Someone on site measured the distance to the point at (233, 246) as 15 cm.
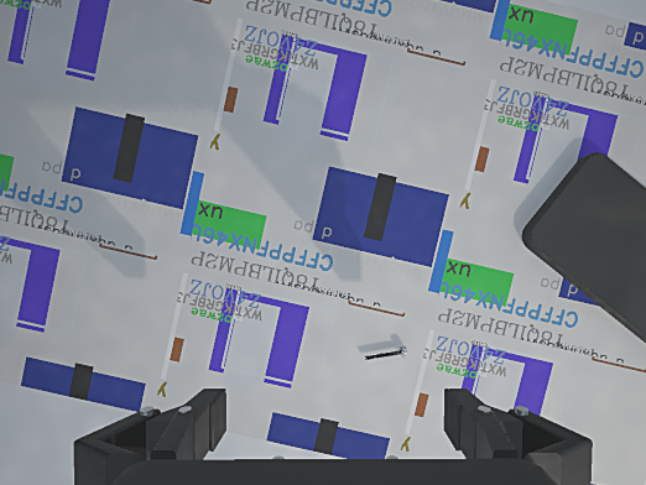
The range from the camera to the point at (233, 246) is 15 cm.
